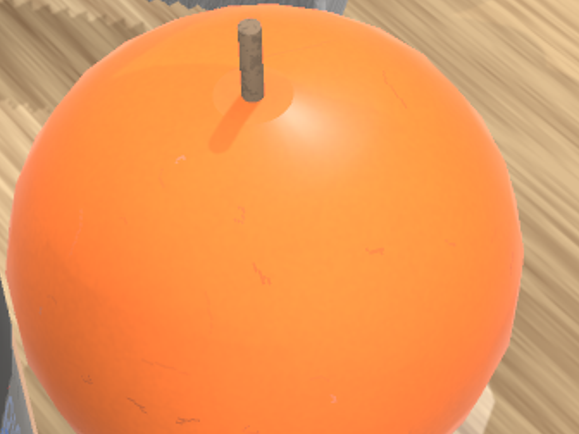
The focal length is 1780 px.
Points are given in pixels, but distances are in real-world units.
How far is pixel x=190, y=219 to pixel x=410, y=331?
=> 26 mm
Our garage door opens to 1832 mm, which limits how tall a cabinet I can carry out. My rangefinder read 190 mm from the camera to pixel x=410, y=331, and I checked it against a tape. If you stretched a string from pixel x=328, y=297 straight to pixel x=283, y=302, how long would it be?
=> 5 mm
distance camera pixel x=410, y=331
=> 190 mm
